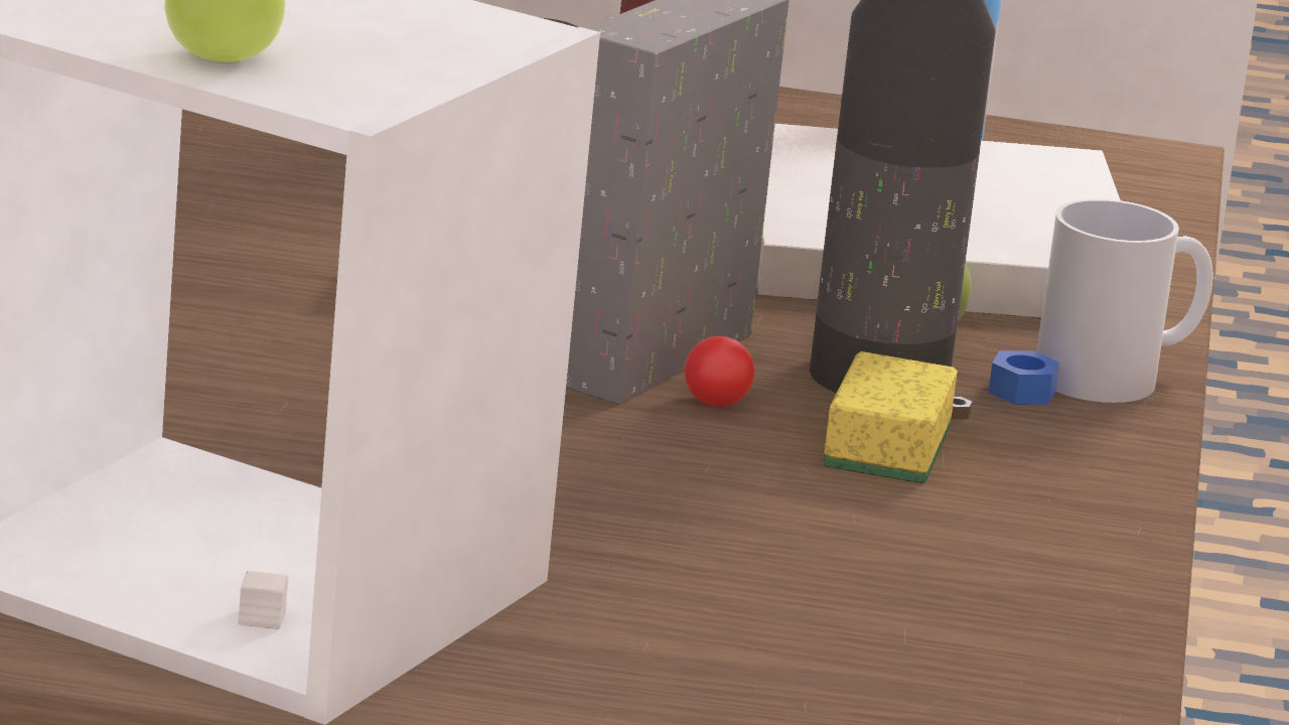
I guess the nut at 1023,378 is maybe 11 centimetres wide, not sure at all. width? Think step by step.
Depth ≈ 278.4 cm
Edge pixels: (991, 373), (1055, 381)
Size in pixels = √((1055 - 991)² + (381 - 373)²) = 64 px
Focal length ≈ 4490 px
Physical size = depth · size in pixels / focal length = 278.4 · 64 / 4490 = 4.0 cm
